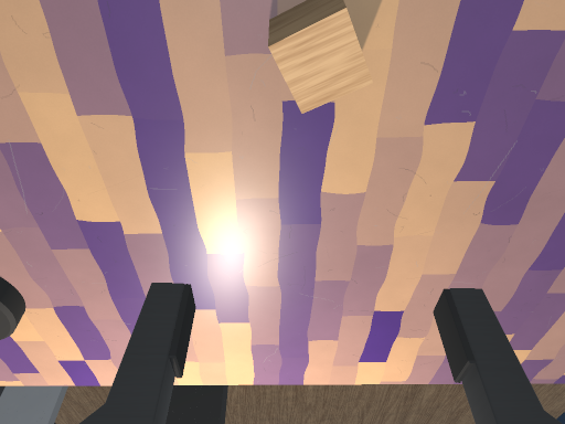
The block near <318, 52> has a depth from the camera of 17 centimeters.
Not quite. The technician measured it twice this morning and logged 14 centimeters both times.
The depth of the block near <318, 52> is 14 centimeters.
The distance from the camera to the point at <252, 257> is 25 centimeters.
